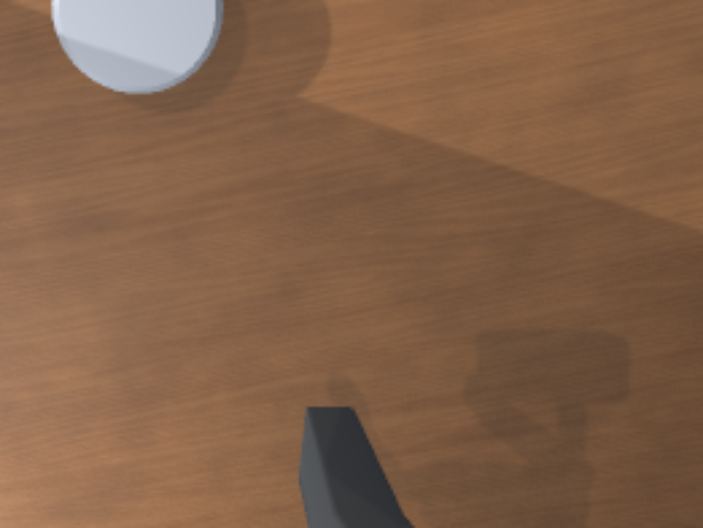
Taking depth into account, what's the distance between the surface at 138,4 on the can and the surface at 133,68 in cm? 3.2 cm
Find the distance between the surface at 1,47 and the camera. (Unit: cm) Roughly 34.1 cm.
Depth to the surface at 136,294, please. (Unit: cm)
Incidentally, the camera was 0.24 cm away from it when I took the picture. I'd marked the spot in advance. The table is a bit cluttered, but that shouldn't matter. It looks closer to 44.1 cm, so I'd double-check that 0.24 cm.
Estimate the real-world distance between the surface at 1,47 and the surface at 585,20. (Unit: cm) About 32.2 cm, straight-line.
